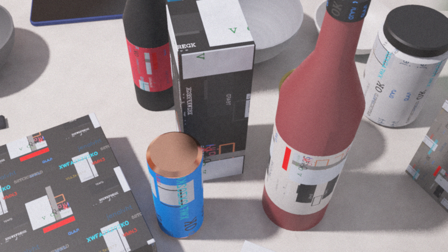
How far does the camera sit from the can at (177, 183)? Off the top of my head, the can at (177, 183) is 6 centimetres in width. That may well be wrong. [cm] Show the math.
Real size ≈ 5.0 cm
Opposite edges: (151, 185), (202, 183)
Size in pixels = √((202 − 151)² + (185 − 183)²) = 51 px
Focal length ≈ 490 px
Depth = focal length × real size / size in pixels = 490 × 5.0 / 51 = 48.0 cm
